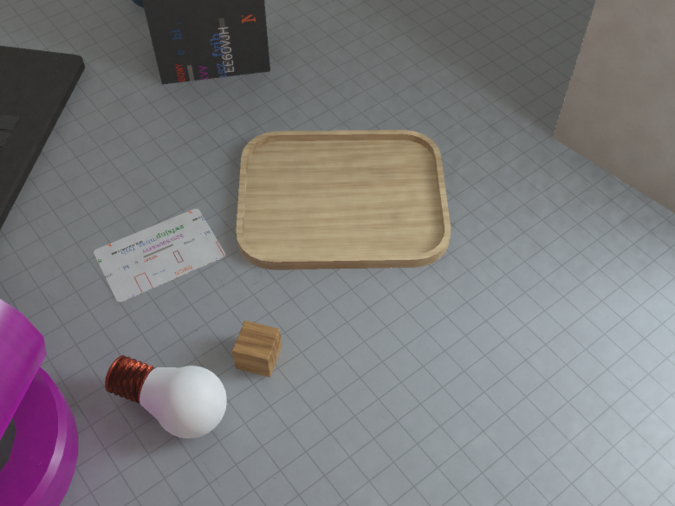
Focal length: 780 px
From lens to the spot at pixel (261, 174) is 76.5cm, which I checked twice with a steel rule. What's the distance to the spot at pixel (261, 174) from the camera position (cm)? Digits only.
76.5
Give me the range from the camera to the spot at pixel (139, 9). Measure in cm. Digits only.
91.8
